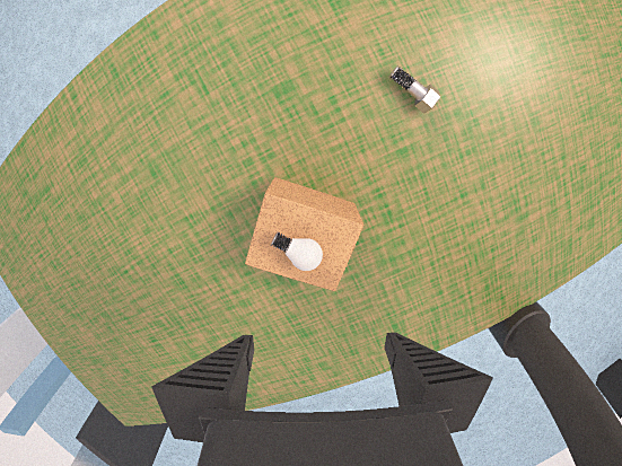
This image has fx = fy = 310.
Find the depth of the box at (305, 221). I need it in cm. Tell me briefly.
Close to 26.4 cm.

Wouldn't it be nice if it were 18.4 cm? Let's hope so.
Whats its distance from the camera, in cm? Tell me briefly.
The depth is 26.4 cm.

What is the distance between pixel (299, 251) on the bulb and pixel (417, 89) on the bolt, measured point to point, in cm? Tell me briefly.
Roughly 18.5 cm.

